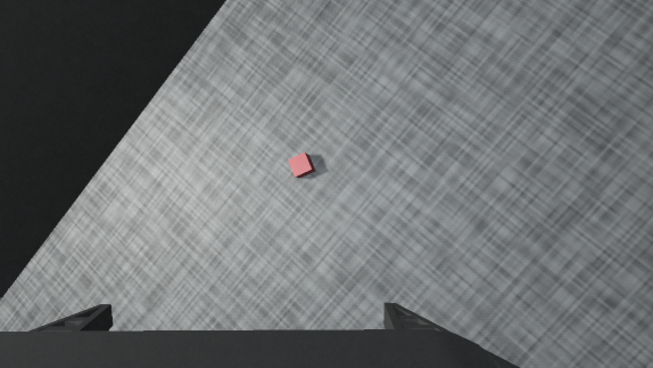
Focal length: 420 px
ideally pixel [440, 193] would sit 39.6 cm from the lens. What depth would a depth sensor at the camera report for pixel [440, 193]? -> about 40.6 cm
